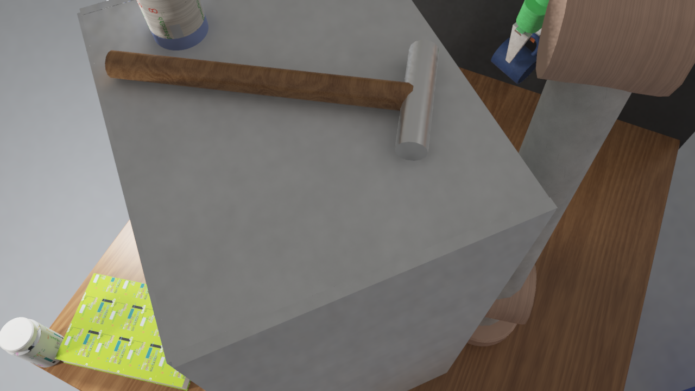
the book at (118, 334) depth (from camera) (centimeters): 99.7
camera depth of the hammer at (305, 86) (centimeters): 46.4
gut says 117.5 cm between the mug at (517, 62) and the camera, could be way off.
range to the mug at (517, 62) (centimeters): 112.7
